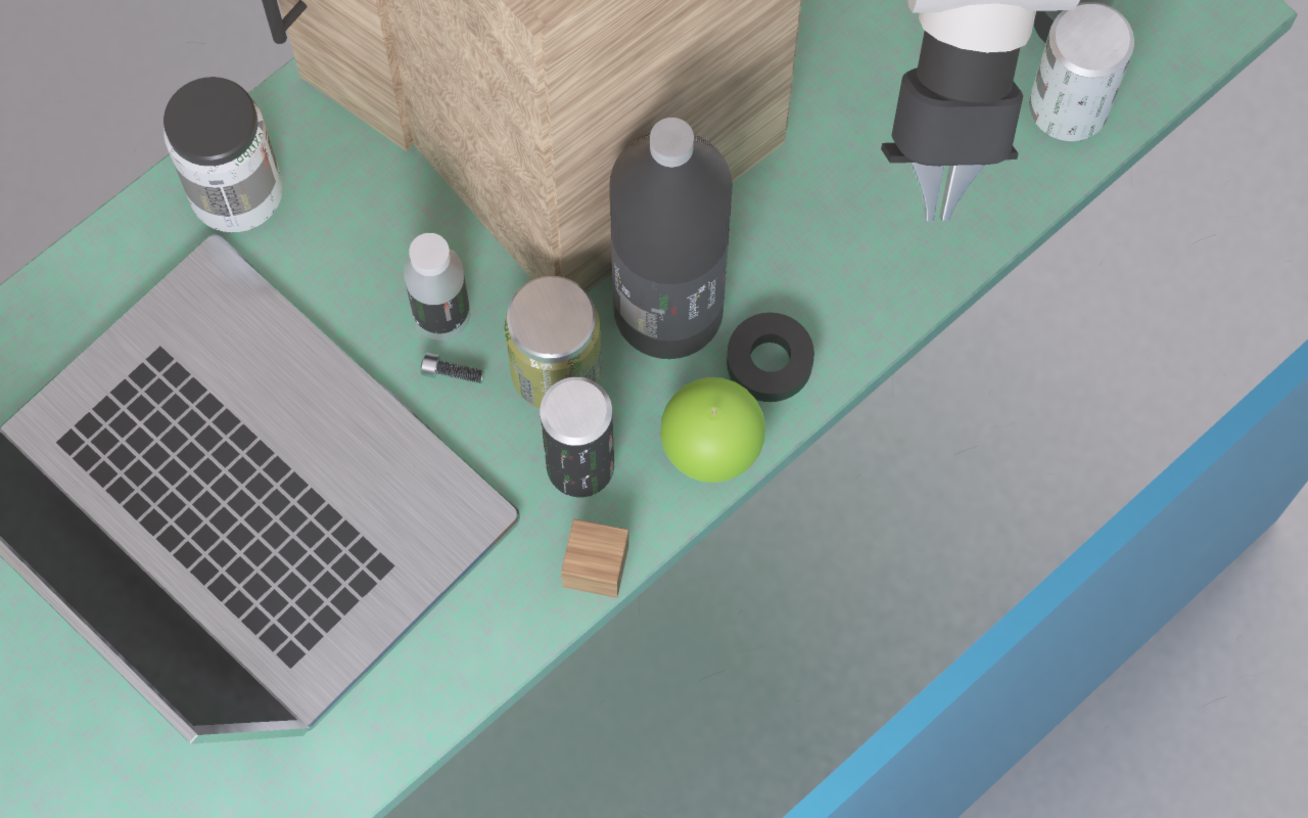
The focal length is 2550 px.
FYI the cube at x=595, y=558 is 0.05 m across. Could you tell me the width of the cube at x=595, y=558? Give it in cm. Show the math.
Physical size ≈ 5.0 cm, as given
No estimate is needed, so the answer is 5.0 cm.
